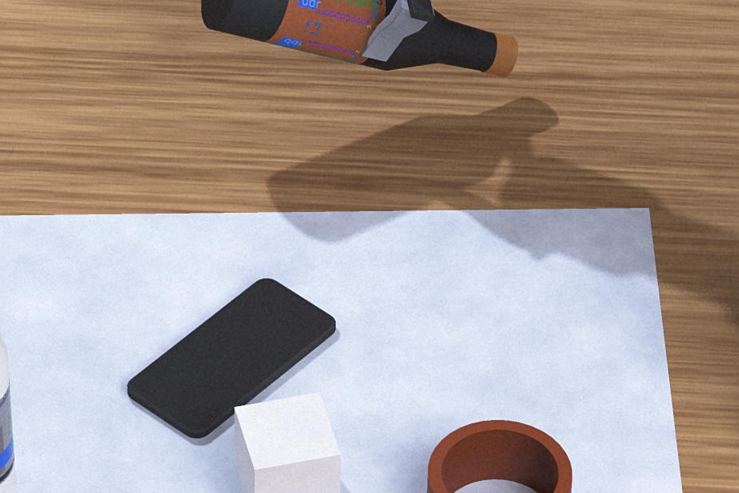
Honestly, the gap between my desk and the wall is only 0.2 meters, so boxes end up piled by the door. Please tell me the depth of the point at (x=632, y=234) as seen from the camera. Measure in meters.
2.93
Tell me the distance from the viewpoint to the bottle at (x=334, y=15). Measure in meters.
2.91
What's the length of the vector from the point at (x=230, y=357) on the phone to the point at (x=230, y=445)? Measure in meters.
0.07
